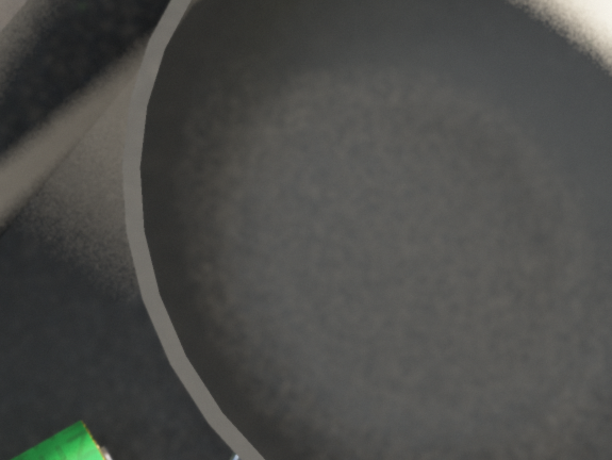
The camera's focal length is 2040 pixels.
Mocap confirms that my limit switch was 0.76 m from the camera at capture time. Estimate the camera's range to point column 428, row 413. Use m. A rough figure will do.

0.37

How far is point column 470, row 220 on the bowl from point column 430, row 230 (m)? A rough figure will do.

0.01

